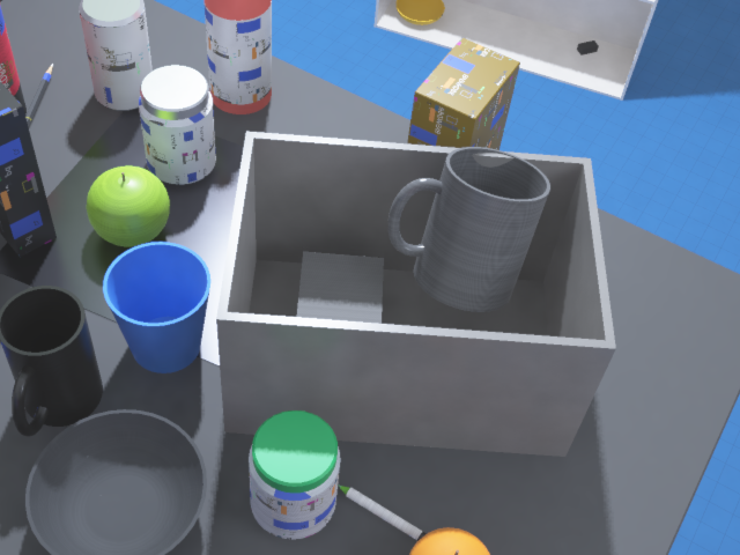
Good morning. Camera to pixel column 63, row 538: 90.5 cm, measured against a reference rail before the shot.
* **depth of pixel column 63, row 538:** 90.5 cm
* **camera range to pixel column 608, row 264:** 117.1 cm
